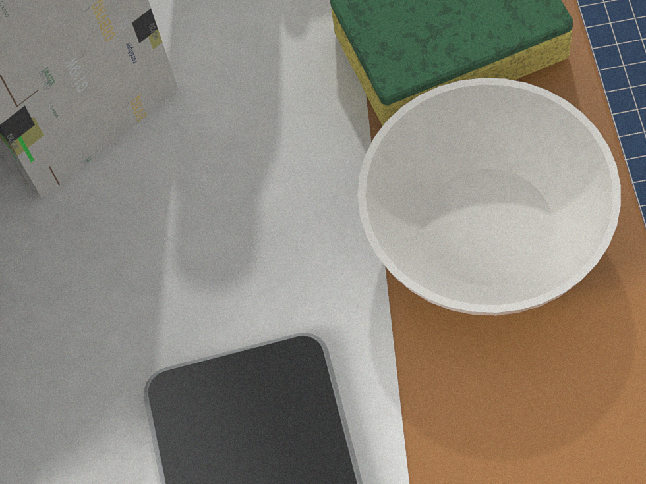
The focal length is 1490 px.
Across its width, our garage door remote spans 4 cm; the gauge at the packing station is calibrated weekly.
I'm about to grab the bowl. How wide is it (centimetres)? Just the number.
9.9
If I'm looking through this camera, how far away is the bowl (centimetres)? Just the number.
59.5
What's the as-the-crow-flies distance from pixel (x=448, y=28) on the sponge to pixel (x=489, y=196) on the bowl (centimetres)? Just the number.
7
